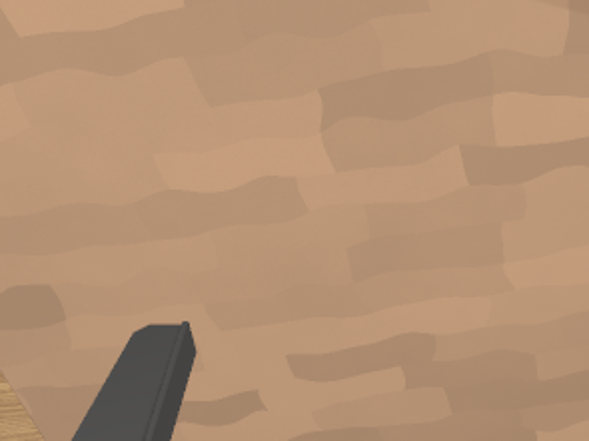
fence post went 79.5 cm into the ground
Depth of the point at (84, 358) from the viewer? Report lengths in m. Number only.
0.314
